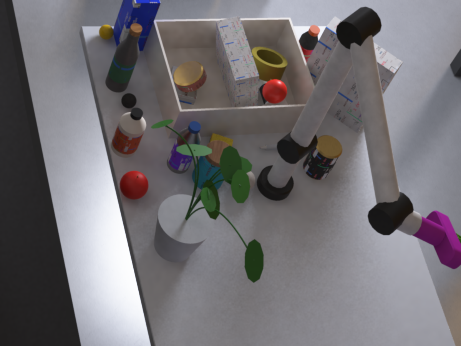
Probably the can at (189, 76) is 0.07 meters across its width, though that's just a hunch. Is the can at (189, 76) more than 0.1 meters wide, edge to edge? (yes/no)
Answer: No.
